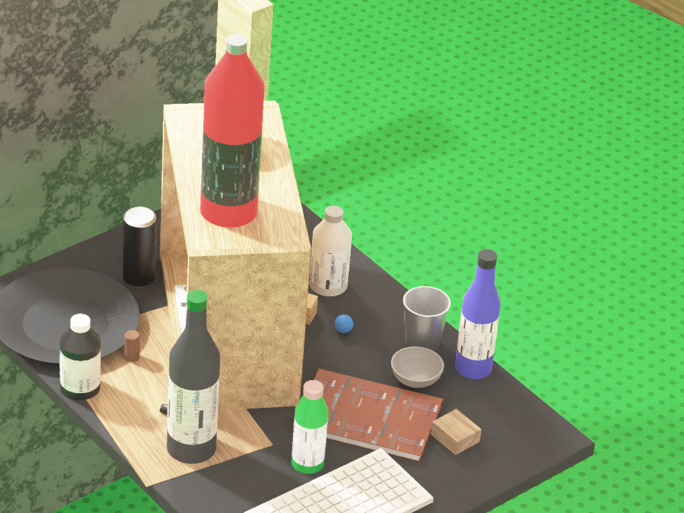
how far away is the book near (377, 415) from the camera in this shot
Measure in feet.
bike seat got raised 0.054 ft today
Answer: 13.2
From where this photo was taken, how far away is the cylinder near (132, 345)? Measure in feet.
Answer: 13.4
